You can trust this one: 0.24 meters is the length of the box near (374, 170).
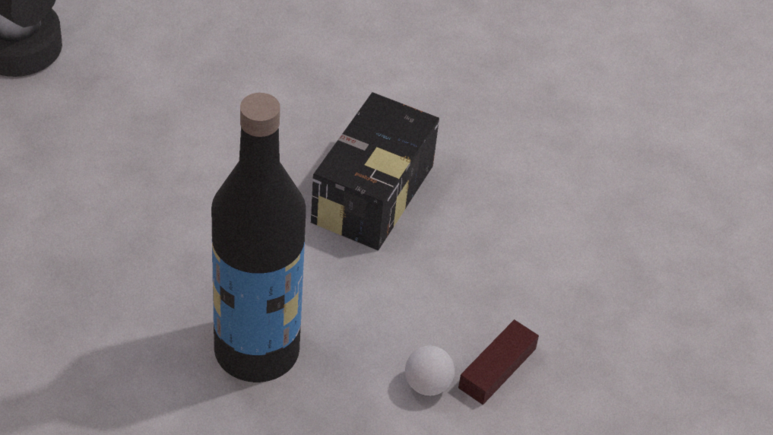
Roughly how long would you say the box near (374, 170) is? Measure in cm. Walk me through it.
True size = 24.0 cm (given)
There's nothing to calculate: the length is 24.0 cm.
